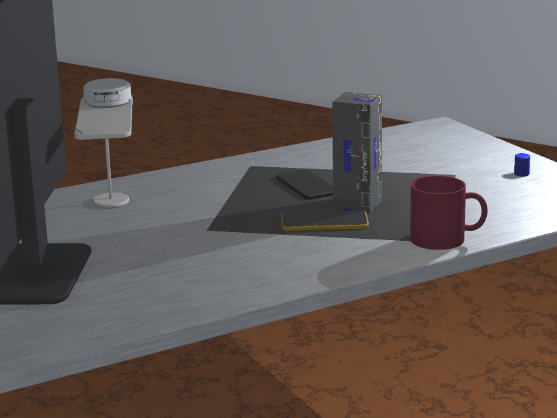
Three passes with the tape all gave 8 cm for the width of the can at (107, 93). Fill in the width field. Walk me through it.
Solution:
Physical size ≈ 8.0 cm (as stated)
No estimate is needed, so the answer is 8.0 cm.
